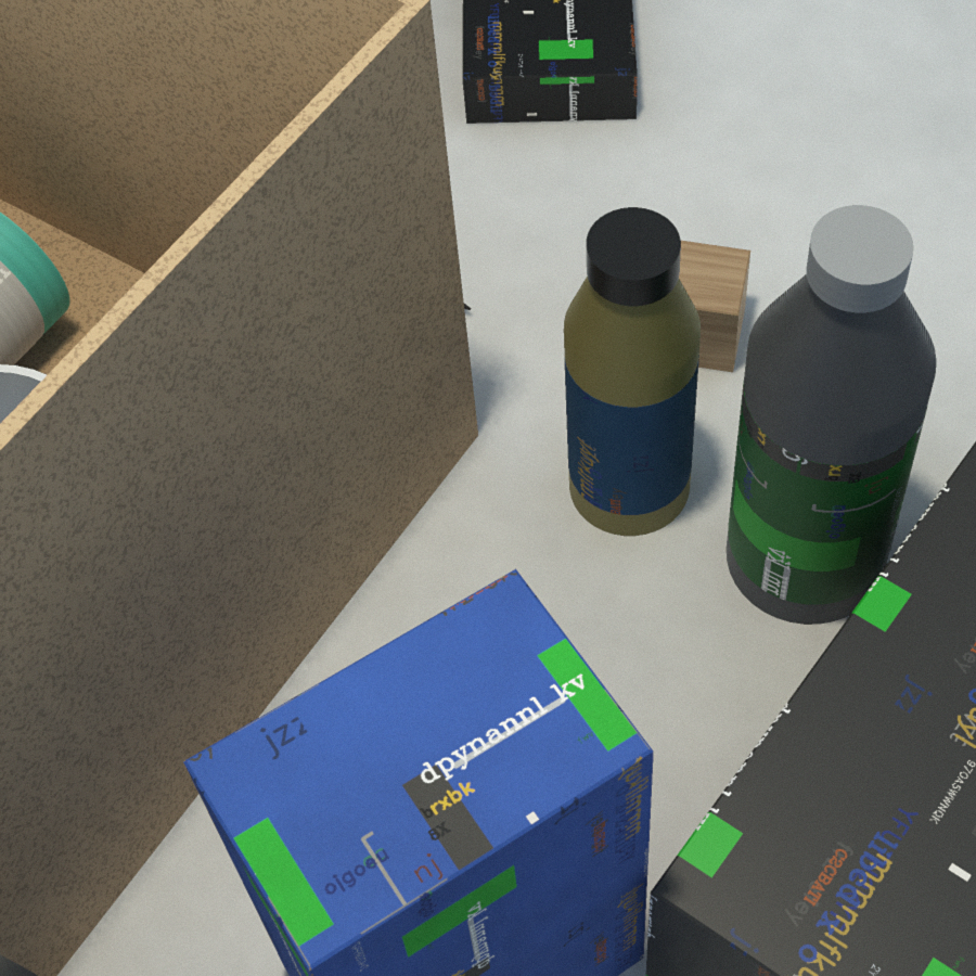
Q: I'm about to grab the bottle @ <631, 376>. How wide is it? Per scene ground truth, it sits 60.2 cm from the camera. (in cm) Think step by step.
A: Distance = 60.2 cm (your figure)
Edge pixels: (565, 371), (697, 371)
Size in the image = 697 - 565 = 132 px
Focal length ≈ 1790 px
Actual size = distance * size in the image / focal length = 60.2 * 132 / 1790 = 4.4 cm
